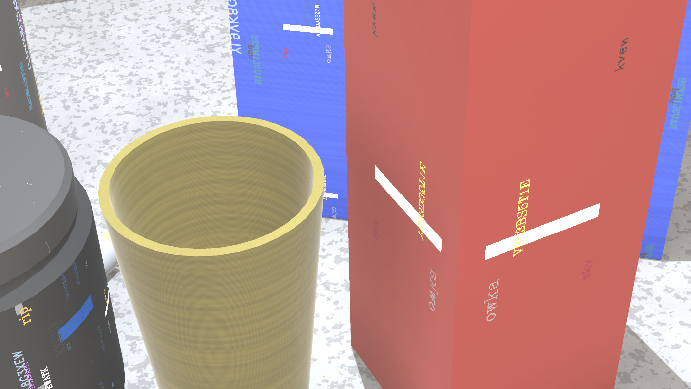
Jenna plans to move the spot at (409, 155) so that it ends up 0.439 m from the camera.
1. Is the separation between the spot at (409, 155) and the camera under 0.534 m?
Yep
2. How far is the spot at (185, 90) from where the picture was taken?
0.58 m
